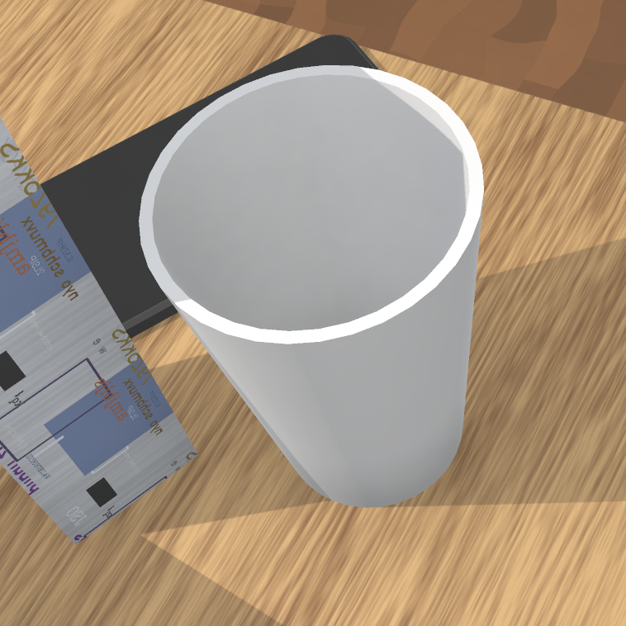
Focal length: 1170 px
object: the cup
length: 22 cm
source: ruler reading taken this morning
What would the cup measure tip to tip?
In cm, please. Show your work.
Real span ~ 22.0 cm, as given
Answer: 22.0 cm
